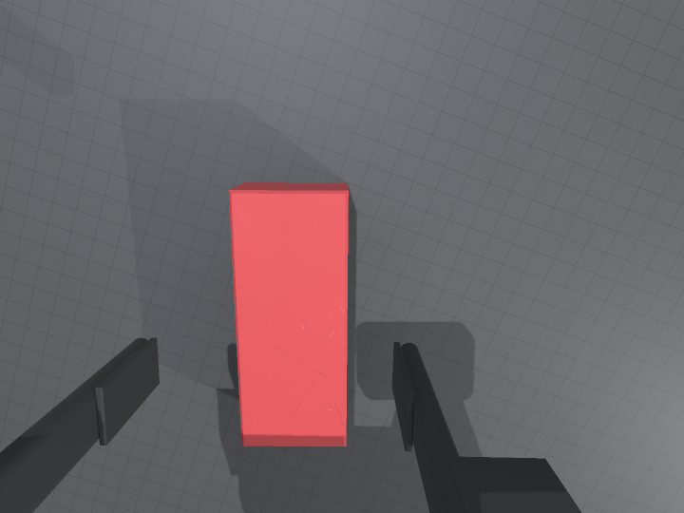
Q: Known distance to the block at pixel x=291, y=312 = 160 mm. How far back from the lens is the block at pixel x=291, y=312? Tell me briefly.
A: Depth: 160 mm.
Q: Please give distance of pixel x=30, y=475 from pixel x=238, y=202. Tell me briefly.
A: Straight line: 93 mm.
